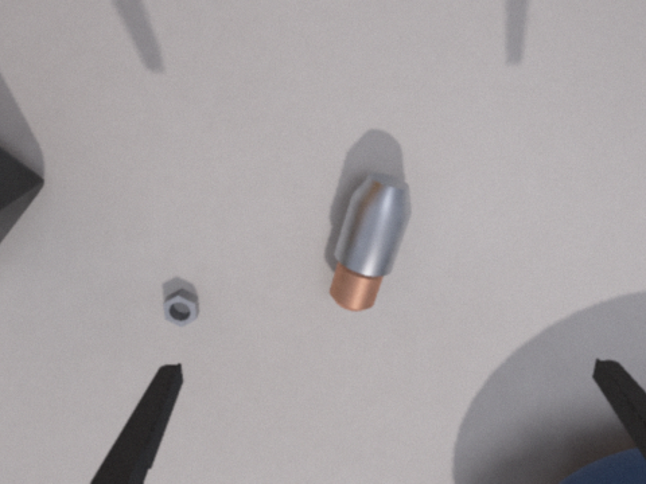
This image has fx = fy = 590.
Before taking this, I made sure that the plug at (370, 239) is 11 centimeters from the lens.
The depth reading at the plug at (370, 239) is 11 centimeters.
